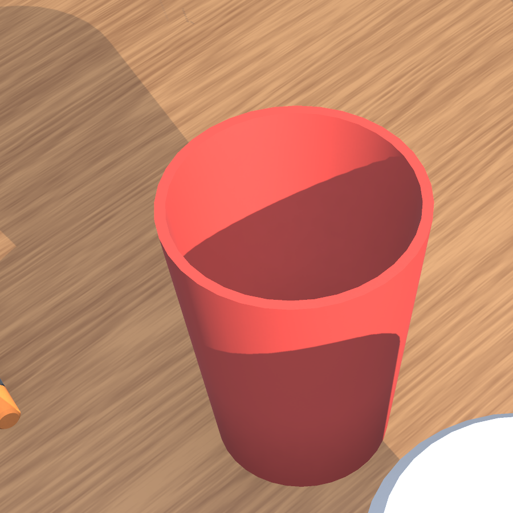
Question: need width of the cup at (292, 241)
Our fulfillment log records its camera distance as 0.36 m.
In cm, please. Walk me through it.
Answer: Distance = 36.0 cm (given)
Edge pixels: (167, 266), (410, 319)
Apparent size = sqrt((410 - 167)^2 + (319 - 266)^2) = 249 px
Focal length: about 1750 px
Actual size = distance * apparent size / focal length = 36.0 * 249 / 1750 = 5.1 cm
